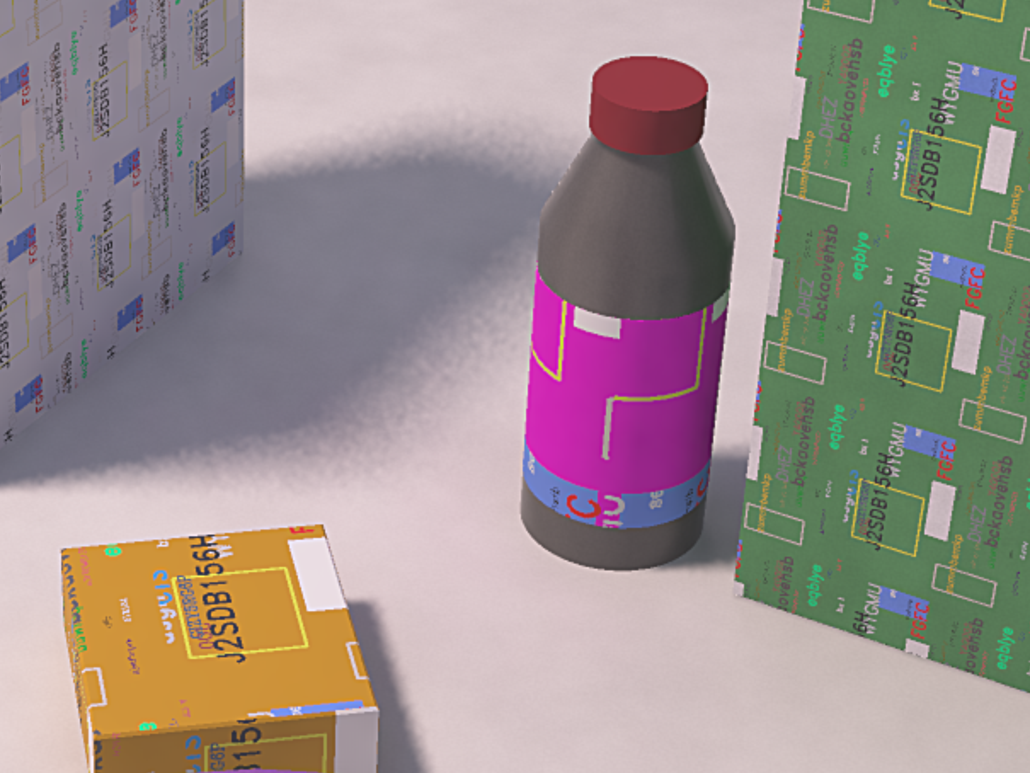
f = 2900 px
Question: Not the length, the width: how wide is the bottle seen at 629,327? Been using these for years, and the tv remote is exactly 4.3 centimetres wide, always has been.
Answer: 5.2 centimetres

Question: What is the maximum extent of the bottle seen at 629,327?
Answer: 14.6 centimetres

